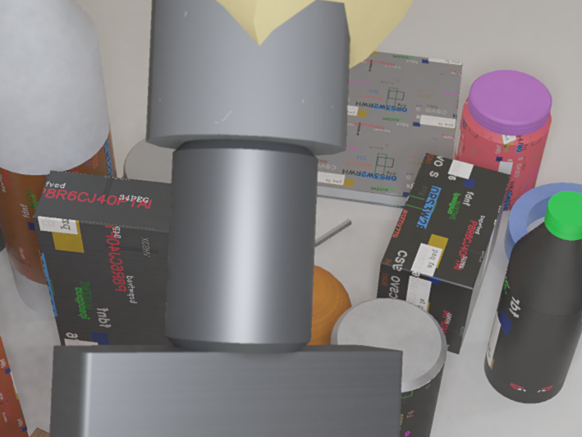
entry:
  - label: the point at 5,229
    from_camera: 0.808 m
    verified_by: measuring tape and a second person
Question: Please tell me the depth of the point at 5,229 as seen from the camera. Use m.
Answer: 0.808 m

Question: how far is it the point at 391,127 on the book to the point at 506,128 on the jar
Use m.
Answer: About 0.139 m

